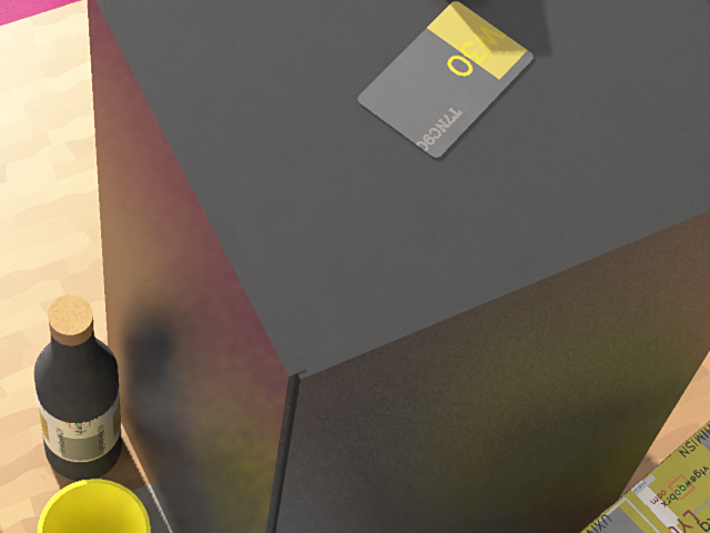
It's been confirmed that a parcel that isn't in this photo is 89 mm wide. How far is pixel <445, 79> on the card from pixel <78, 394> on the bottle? Approx. 451 mm.
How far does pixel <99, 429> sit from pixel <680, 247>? Approx. 537 mm.
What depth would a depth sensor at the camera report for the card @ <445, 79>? Approx. 967 mm.
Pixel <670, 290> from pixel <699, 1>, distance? Approx. 159 mm.
